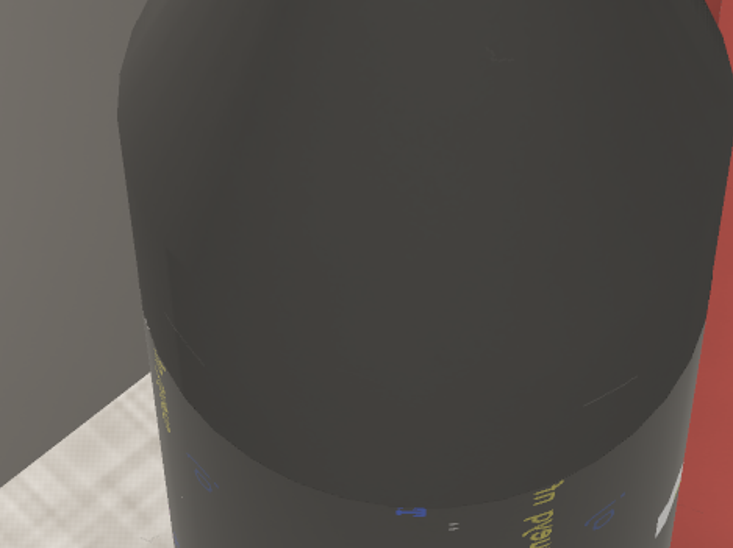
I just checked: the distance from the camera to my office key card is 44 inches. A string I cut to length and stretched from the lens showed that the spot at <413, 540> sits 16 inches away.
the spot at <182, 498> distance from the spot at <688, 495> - 4 inches
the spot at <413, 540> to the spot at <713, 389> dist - 4 inches
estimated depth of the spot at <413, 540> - 16 inches
